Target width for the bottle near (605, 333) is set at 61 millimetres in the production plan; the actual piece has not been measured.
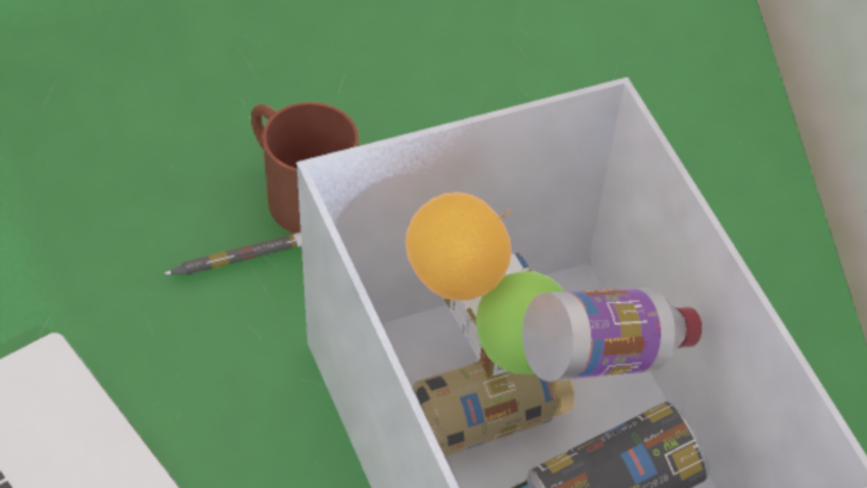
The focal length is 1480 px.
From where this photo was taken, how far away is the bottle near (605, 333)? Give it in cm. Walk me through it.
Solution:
Actual size ≈ 6.0 cm
Endpoints: (609, 289), (614, 375)
Size in the image = √((614 - 609)² + (375 - 289)²) = 86 px
Depth = focal length · actual size / size in the image = 1480 · 6.0 / 86 = 103.3 cm
